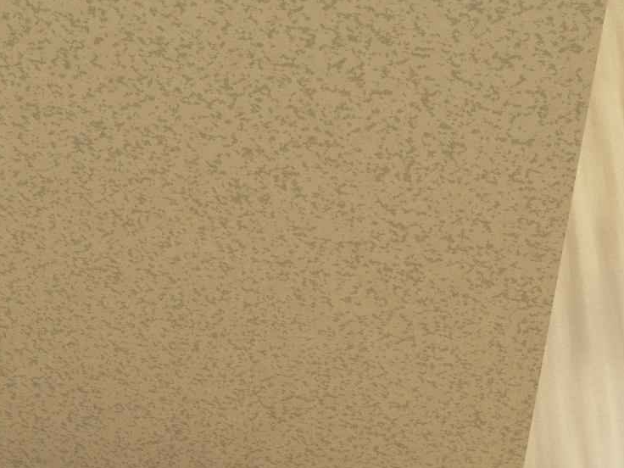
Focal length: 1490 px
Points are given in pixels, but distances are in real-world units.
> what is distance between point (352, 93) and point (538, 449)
0.193 metres.
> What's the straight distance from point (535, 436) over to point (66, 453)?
0.135 metres.
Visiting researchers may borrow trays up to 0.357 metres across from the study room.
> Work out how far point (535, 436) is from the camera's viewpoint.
0.418 metres.
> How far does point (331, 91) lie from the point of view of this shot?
0.251 metres.
